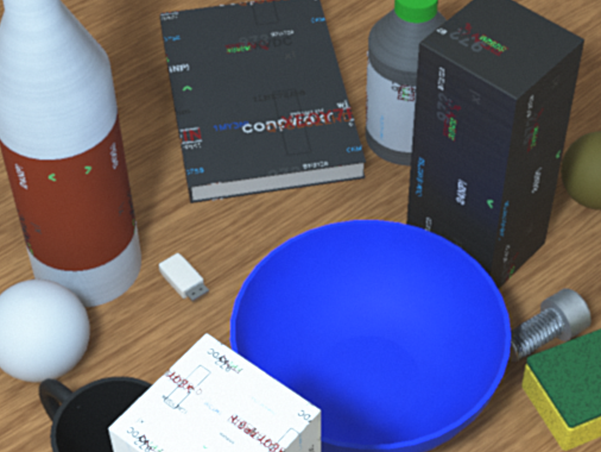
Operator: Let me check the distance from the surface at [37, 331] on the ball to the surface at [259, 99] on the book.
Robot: Measured in 3D, the distance from the surface at [37, 331] on the ball to the surface at [259, 99] on the book is 28.2 centimetres.
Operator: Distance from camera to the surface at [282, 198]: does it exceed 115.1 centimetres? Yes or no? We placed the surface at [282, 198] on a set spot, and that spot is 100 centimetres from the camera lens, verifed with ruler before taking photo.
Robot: No.
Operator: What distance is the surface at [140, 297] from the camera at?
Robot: Seen from the camera, the surface at [140, 297] lies at a depth of 94.3 centimetres.
